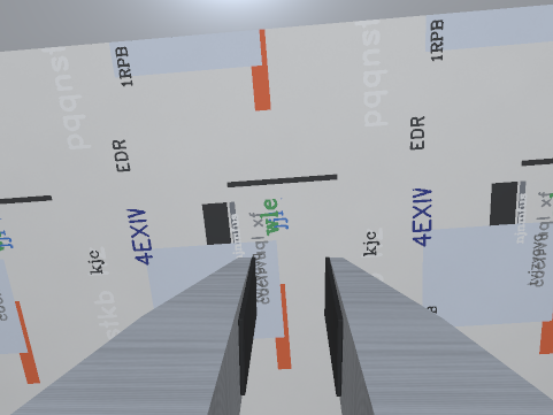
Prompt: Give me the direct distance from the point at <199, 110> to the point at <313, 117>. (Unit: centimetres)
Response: 4.1

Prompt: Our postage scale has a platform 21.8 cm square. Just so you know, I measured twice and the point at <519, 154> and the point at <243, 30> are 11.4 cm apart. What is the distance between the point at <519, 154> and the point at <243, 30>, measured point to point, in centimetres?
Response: 11.4

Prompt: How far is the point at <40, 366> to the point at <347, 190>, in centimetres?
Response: 15.6

